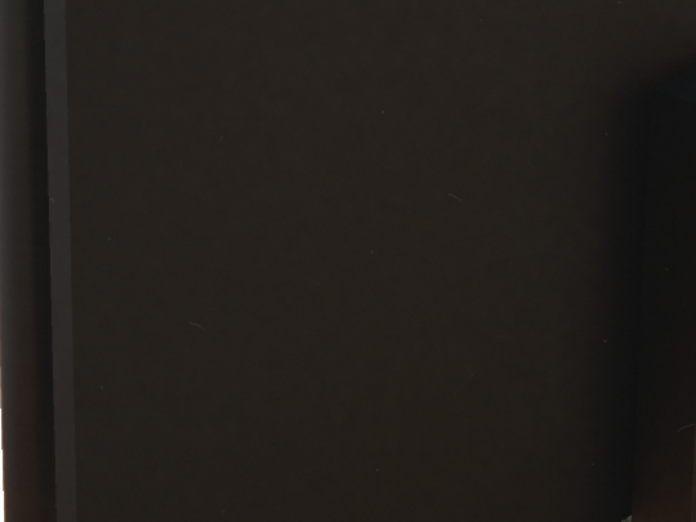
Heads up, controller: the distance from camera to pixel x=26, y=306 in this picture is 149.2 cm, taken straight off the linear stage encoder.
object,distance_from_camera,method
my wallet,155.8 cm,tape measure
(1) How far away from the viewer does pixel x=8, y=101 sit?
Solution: 145.8 cm
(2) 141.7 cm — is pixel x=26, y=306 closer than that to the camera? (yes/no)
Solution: no
